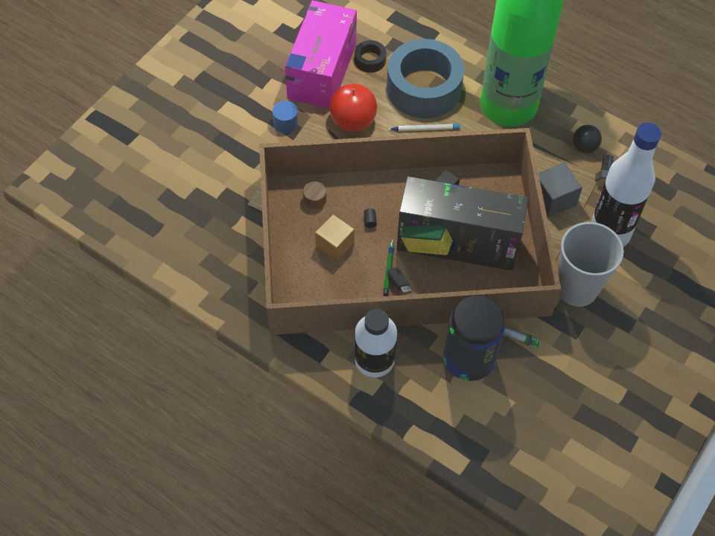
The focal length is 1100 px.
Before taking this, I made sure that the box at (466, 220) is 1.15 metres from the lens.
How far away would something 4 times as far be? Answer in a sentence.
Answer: Going by the figure you gave, it's 4.6 metres.
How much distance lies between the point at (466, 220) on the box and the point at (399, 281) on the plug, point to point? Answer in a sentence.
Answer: It comes to 0.1 metres.
